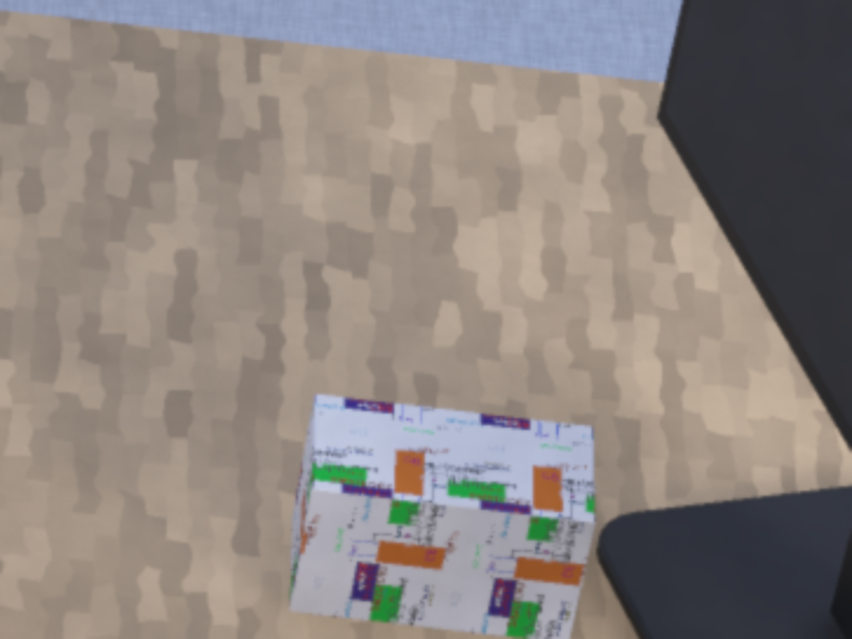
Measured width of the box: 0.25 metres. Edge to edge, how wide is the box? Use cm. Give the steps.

Real span ~ 25.0 cm (from the question)
Answer: 25.0 cm
